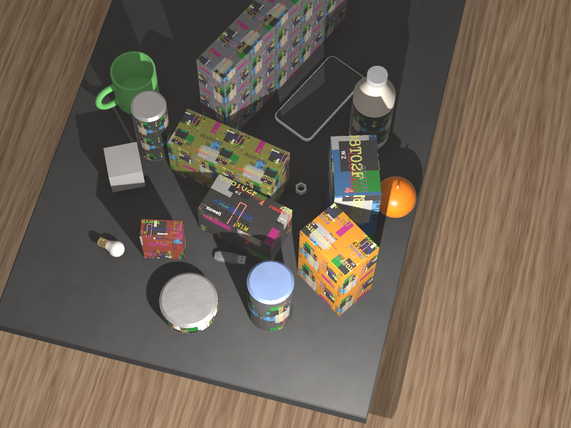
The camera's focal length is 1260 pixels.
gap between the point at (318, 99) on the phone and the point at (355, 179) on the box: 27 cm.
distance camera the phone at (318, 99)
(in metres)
1.9 m.
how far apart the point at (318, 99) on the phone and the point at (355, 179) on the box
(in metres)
0.27 m.
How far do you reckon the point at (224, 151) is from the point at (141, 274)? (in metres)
0.21 m.
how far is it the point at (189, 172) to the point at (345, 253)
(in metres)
0.31 m.
